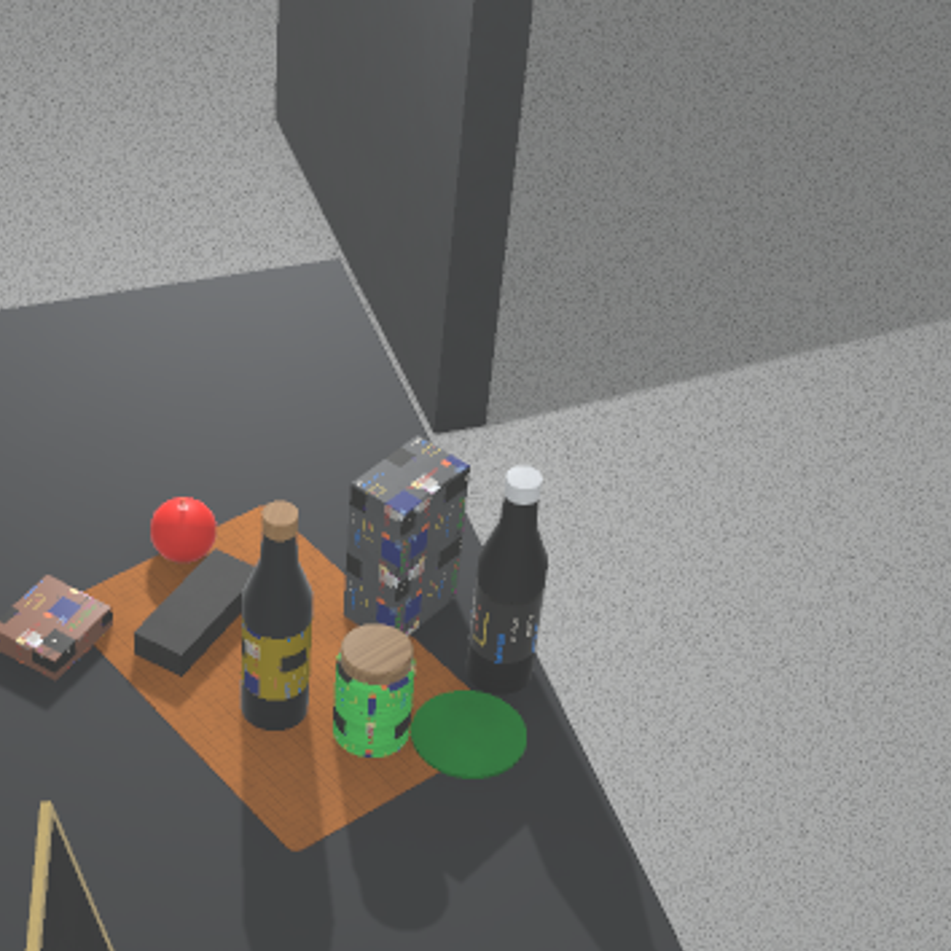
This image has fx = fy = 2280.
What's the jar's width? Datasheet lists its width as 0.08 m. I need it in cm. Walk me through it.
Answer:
Actual size = 8.0 cm (from the question)
Answer: 8.0 cm
